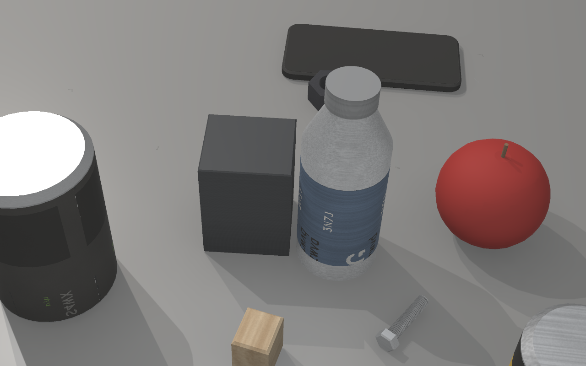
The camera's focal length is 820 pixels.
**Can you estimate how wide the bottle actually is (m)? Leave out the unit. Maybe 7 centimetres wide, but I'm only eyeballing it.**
0.051

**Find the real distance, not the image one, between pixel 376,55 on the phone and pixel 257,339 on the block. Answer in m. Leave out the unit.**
0.308

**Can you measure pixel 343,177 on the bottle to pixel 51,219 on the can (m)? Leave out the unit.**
0.158

